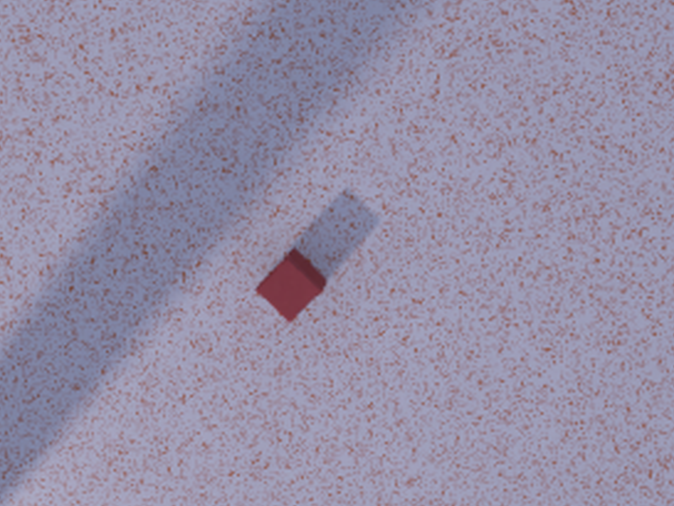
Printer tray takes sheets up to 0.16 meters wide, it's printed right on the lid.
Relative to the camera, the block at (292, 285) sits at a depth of 0.377 meters.
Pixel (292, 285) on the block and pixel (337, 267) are 0.029 meters apart.
